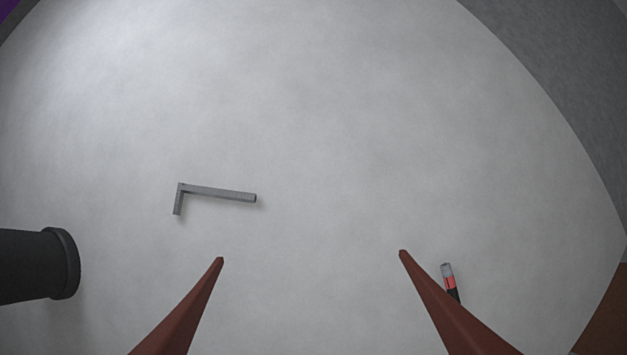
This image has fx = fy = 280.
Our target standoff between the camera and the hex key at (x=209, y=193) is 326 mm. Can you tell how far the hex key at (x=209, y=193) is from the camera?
245 mm
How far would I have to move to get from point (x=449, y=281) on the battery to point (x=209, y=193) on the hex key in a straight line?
235 mm
